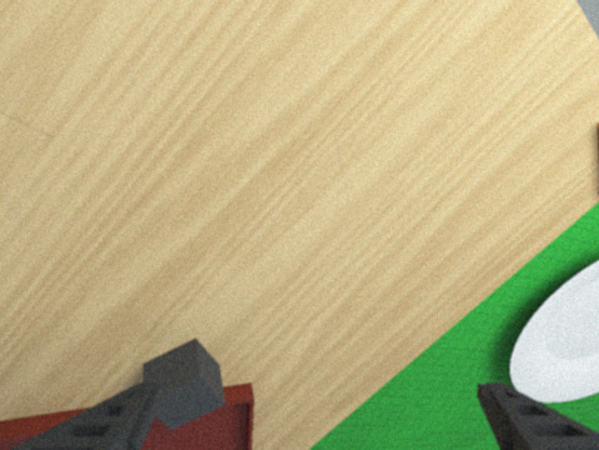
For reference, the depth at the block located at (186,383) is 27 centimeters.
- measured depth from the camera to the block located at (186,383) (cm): 27
